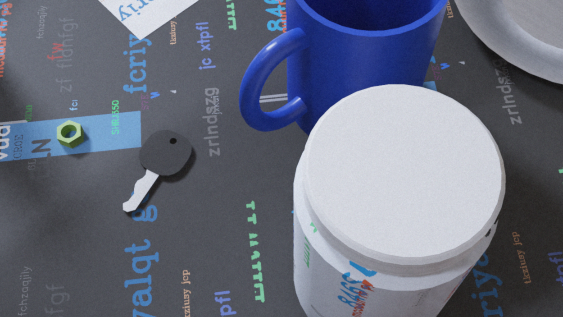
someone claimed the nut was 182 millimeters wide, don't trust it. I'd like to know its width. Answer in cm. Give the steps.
Depth ≈ 36.3 cm
Edges: (58, 141), (82, 127)
Span in the image = √((82 - 58)² + (141 - 127)²) = 28 px
Focal length ≈ 660 px
Physical span = depth × span in the image / focal length = 36.3 × 28 / 660 = 1.5 cm
